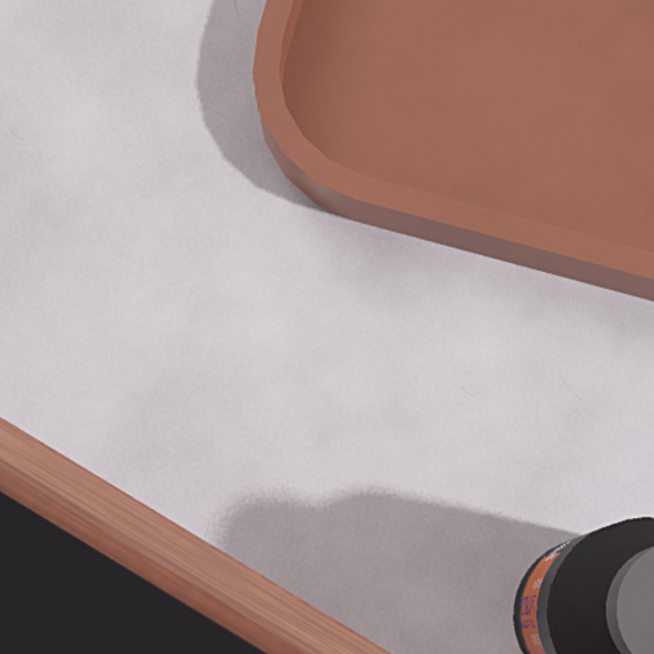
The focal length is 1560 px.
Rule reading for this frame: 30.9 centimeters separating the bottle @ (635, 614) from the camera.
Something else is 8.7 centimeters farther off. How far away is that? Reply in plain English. Going by the figure you gave, it's 39.6 centimeters.
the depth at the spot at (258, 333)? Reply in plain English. It's 43.8 centimeters away.
